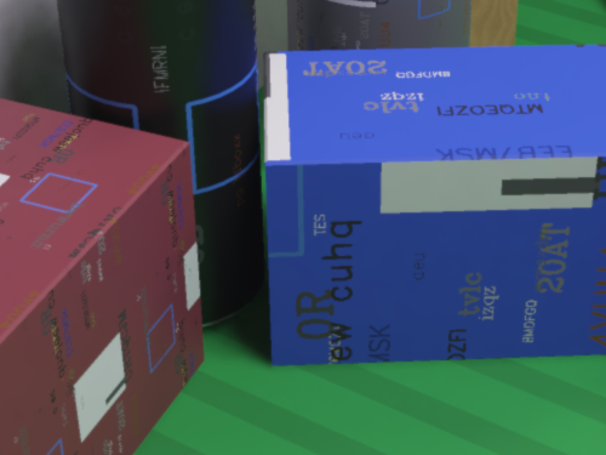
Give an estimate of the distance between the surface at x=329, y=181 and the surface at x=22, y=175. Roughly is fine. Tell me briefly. Somewhere around 8 centimeters.
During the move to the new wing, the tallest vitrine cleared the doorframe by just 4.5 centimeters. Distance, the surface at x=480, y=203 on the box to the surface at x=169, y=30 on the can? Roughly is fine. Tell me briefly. Just about 9 centimeters.
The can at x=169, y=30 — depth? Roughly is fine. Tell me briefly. Looks like 39 centimeters.
